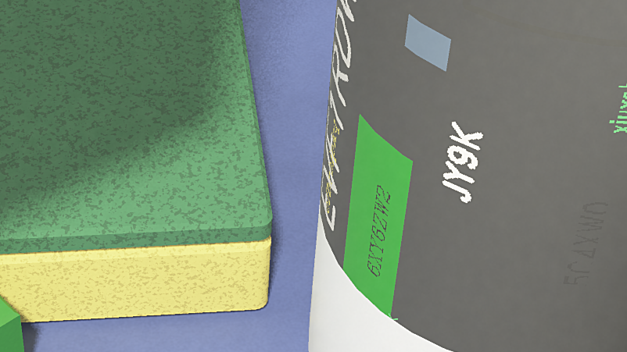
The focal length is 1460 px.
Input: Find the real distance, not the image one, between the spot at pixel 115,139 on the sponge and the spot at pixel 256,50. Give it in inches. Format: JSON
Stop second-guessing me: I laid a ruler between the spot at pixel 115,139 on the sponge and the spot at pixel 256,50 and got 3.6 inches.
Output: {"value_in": 3.6}
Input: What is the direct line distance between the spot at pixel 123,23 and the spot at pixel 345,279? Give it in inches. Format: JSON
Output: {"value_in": 4.6}
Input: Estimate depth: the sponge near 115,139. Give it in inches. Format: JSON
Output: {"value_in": 14.1}
